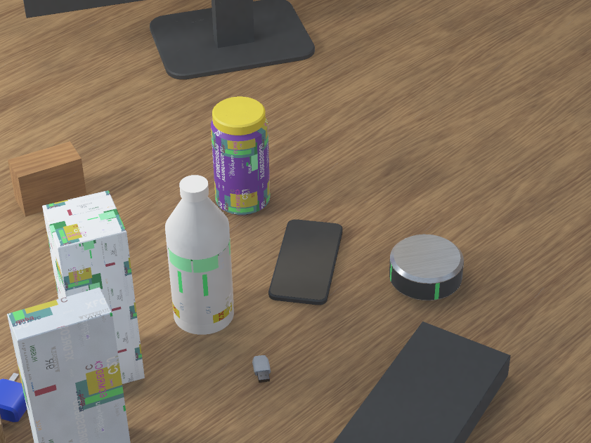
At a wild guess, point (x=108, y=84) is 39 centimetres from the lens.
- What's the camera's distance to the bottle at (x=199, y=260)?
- Along the camera's viewing axis, the bottle at (x=199, y=260) is 140 centimetres out.
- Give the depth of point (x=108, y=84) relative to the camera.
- The distance from the camera to point (x=108, y=84) is 185 centimetres.
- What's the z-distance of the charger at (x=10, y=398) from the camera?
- The charger at (x=10, y=398) is at a depth of 136 centimetres.
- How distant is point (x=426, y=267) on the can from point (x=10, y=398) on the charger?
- A string stretched from point (x=10, y=398) on the charger to point (x=426, y=267) on the can would measure 48 centimetres.
